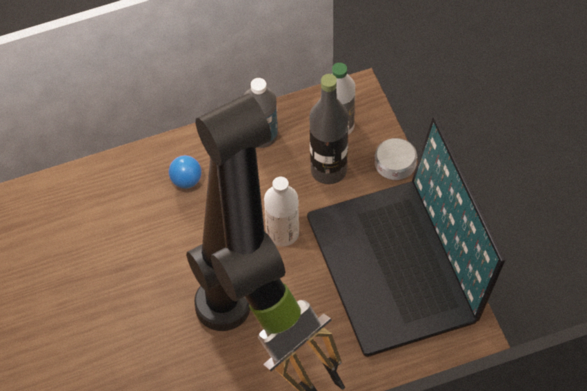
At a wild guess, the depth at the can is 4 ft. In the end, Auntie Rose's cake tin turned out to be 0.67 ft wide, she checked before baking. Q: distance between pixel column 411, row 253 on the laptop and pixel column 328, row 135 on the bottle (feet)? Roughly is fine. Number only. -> 1
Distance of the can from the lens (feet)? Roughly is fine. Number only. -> 11
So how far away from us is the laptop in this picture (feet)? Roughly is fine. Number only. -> 11
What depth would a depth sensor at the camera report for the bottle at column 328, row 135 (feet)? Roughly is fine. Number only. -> 11
